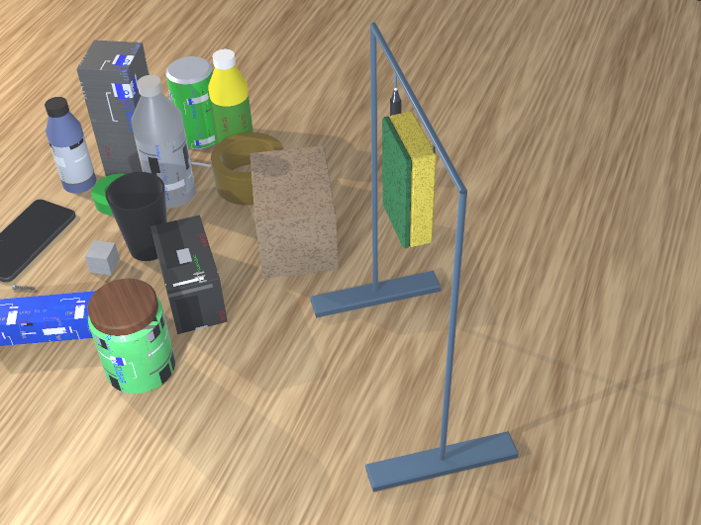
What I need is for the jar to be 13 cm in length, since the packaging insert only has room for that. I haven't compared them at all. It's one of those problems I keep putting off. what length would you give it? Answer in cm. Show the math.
Distance ≈ 108.2 cm
Edge pixels: (114, 281), (150, 390)
Size in the image = sqrt((150 - 114)^2 + (390 - 281)^2) = 115 px
Focal length ≈ 960 px
True size = distance * size in the image / focal length = 108.2 * 115 / 960 = 13.0 cm
